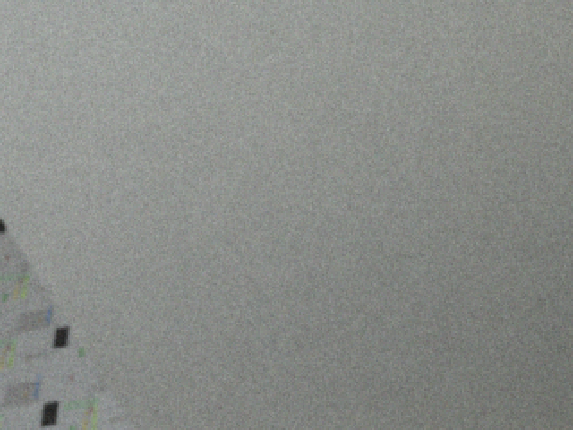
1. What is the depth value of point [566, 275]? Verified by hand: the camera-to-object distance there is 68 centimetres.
68 centimetres.
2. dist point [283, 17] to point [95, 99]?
13.1 centimetres.
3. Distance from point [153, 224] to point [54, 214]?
6.7 centimetres.
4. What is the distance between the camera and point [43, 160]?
56.4 centimetres.
